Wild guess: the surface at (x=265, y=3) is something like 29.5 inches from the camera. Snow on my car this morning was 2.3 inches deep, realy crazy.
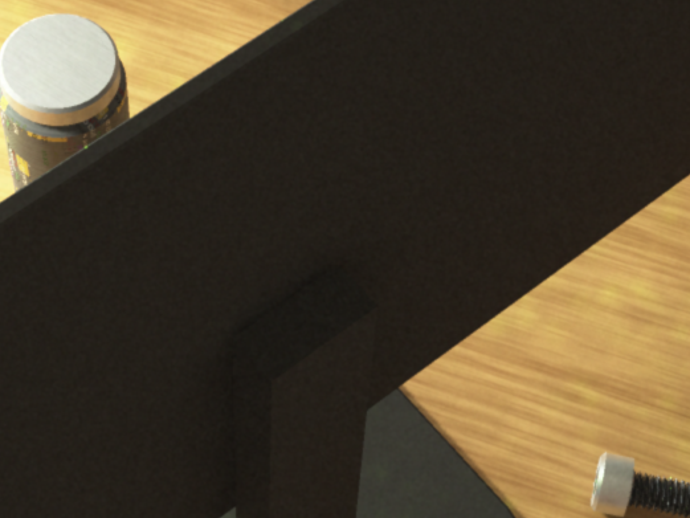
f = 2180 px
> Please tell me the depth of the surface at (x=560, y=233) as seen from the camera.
41.4 inches
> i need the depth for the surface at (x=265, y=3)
51.1 inches
